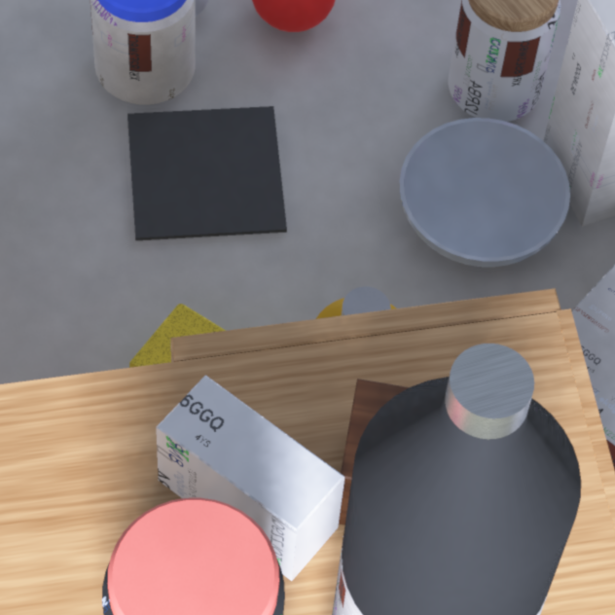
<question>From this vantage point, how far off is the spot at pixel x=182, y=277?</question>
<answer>Approx. 146.7cm</answer>
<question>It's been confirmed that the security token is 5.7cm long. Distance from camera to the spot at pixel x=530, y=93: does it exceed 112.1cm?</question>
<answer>Yep</answer>
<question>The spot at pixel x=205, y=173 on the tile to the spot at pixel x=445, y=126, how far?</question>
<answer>Approx. 17.5cm</answer>
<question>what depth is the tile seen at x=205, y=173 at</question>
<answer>Approx. 150.7cm</answer>
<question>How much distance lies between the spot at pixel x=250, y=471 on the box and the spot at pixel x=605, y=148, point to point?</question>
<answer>Approx. 52cm</answer>
